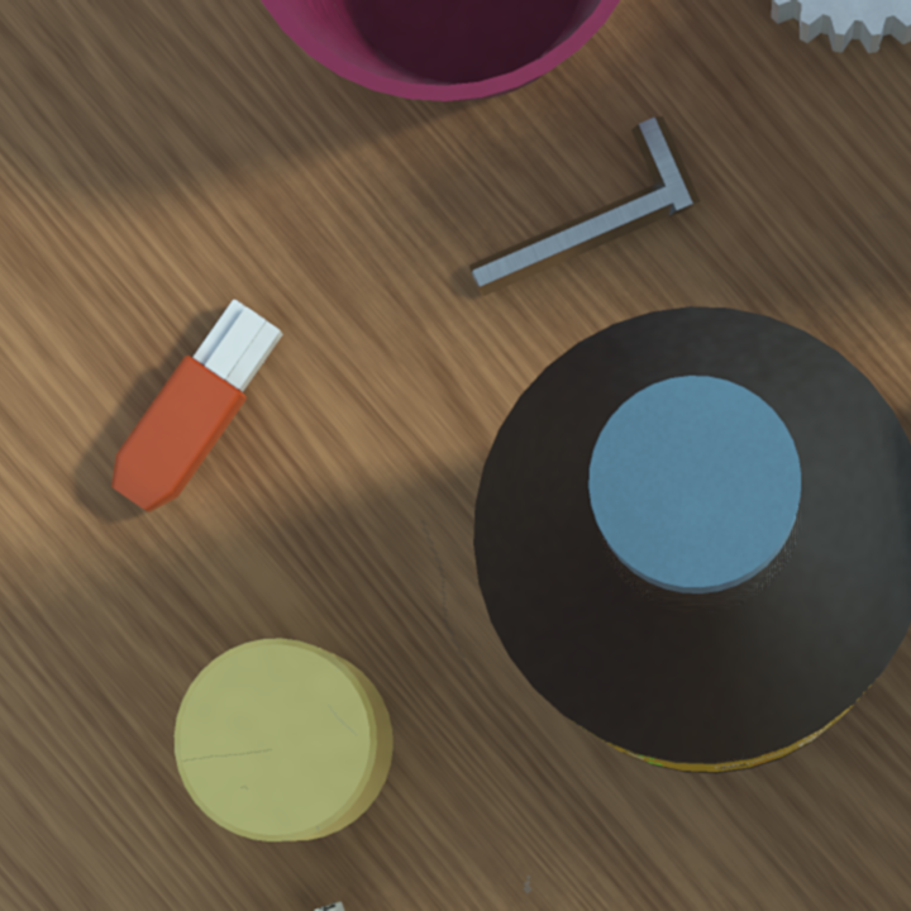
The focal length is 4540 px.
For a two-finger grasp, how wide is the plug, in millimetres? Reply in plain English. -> Something like 15 millimeters.
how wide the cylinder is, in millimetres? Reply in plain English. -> It measures about 44 millimeters.
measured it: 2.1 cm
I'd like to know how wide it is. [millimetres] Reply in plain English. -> The answer is 21 millimeters.
